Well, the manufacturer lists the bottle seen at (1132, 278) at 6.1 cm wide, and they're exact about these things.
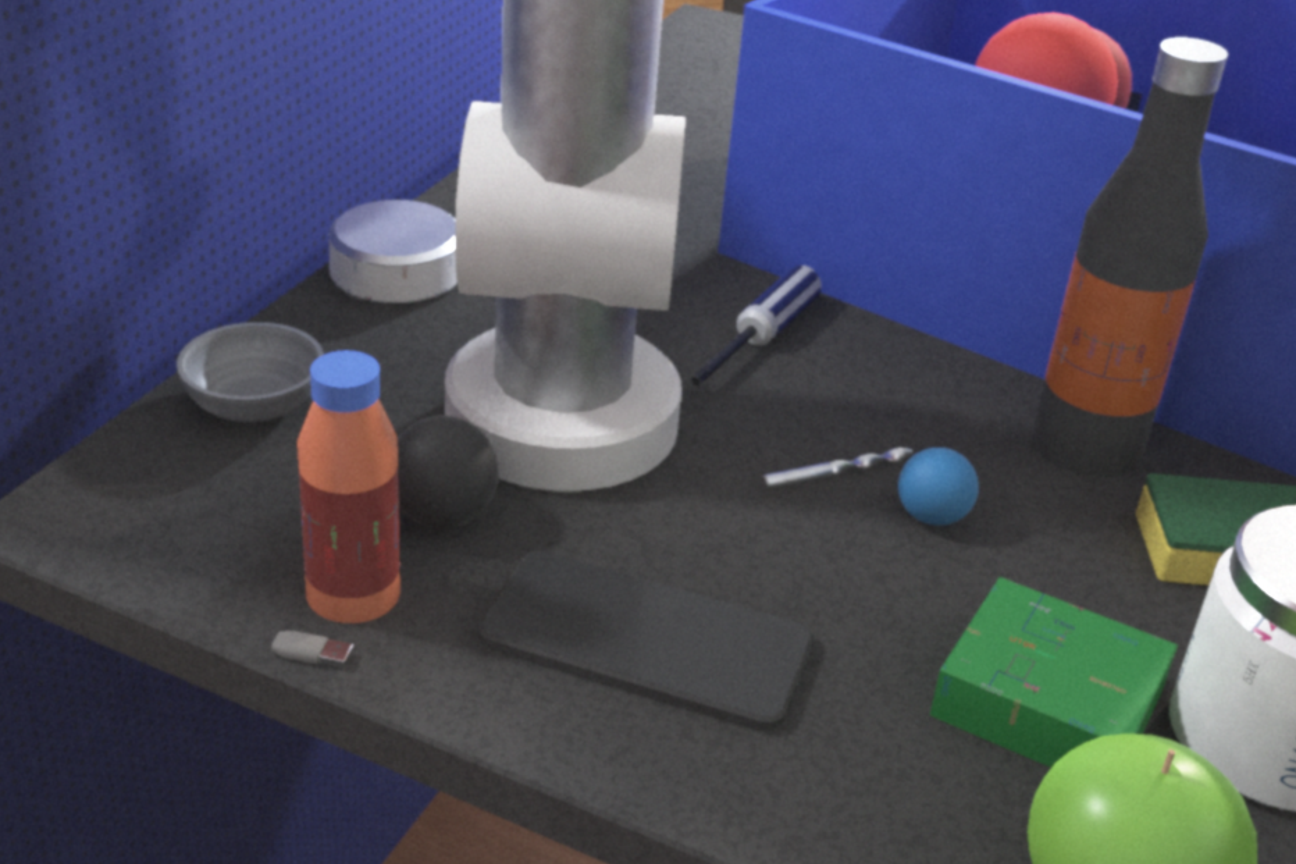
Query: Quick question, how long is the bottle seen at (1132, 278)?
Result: 24.6 cm
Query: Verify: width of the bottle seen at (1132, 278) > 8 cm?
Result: nope
